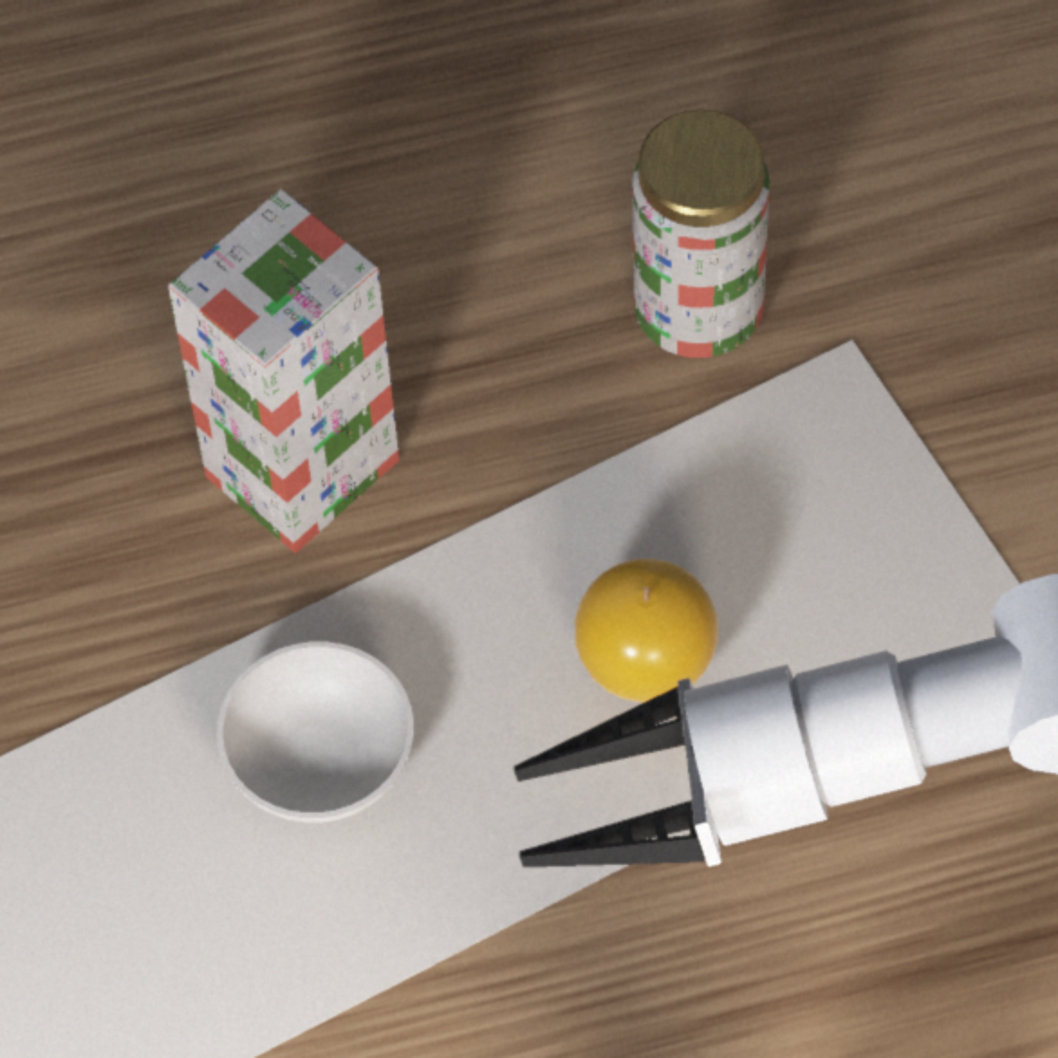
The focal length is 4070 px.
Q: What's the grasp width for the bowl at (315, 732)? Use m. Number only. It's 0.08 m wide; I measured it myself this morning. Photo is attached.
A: 0.08
